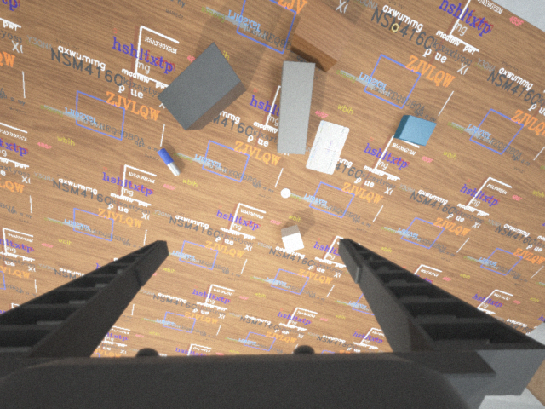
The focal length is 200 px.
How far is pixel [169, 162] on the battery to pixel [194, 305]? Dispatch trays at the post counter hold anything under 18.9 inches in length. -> 14.1 inches
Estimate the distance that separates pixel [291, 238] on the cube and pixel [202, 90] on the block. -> 11.2 inches
